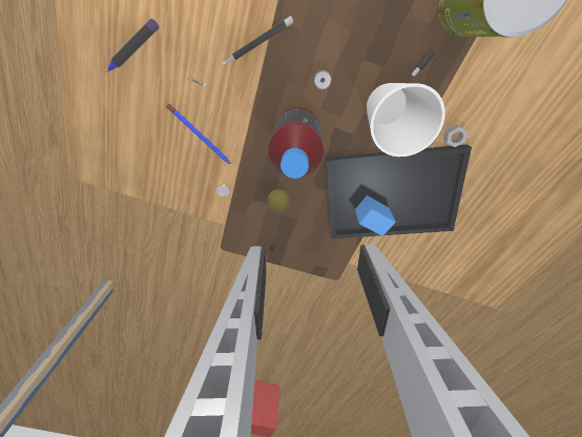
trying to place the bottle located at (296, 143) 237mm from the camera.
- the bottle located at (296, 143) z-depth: 315mm
